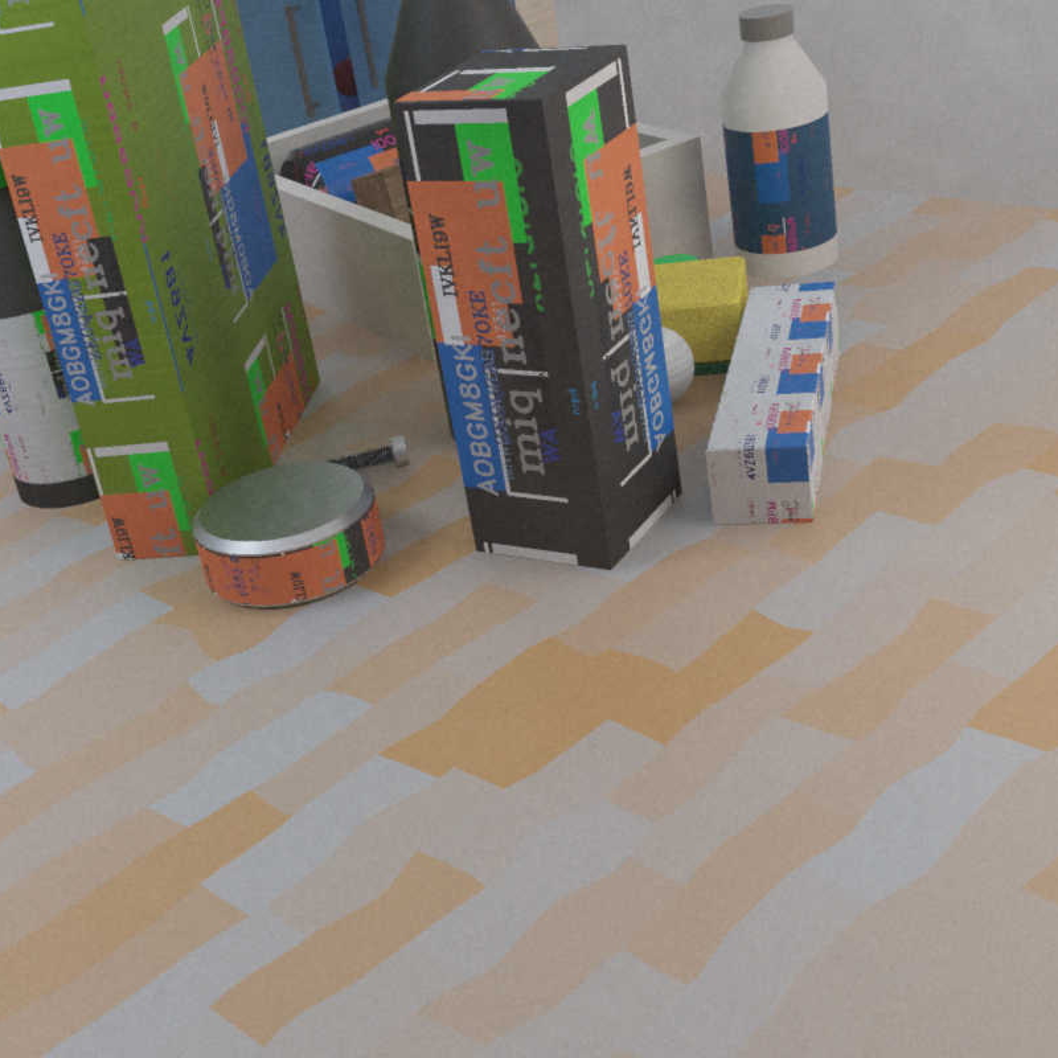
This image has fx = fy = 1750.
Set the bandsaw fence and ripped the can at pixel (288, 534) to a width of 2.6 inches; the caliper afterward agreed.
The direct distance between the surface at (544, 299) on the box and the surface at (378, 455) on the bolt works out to 6.2 inches.
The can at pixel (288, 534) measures 2.6 inches across.
